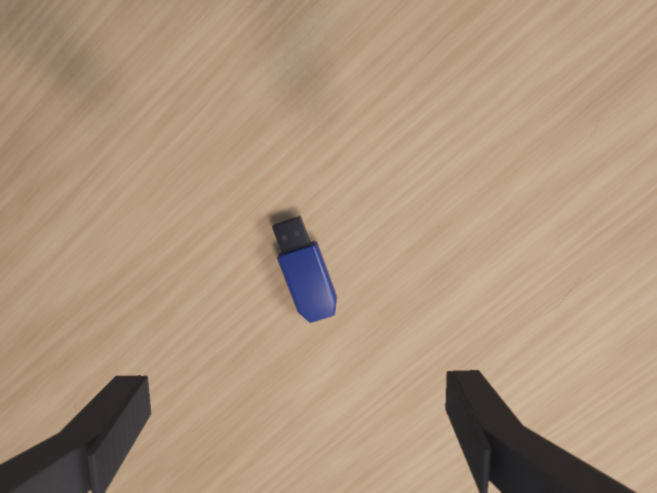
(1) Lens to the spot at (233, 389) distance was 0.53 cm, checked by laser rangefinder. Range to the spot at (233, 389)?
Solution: About 24.5 cm, going by the photo. Is 0.53 cm a typo?
